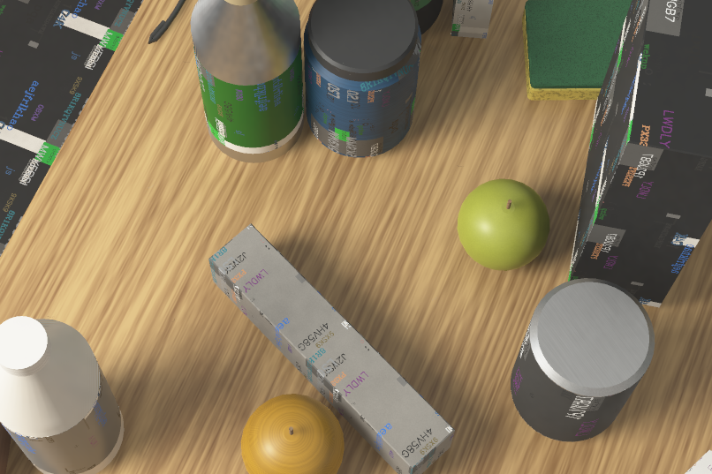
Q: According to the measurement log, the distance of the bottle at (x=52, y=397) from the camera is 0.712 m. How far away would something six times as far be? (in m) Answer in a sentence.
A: It works out to 4.272 m.
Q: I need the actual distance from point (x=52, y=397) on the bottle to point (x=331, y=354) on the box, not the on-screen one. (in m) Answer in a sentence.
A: Point (x=52, y=397) on the bottle and point (x=331, y=354) on the box are 0.168 m apart.
